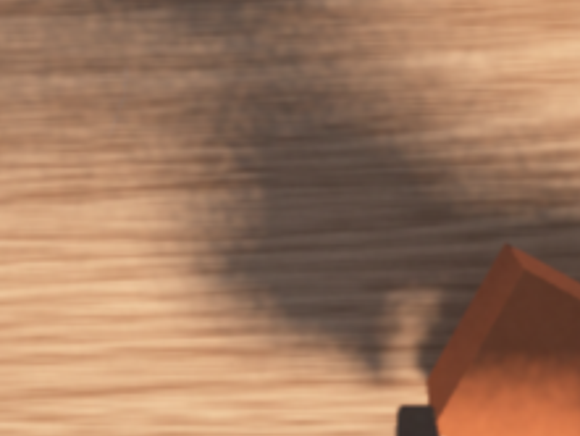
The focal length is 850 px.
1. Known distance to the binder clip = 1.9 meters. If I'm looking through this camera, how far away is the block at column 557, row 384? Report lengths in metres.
0.172 meters
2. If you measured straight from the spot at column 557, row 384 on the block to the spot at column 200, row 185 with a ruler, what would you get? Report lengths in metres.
0.091 meters
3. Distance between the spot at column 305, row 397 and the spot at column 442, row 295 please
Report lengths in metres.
0.041 meters
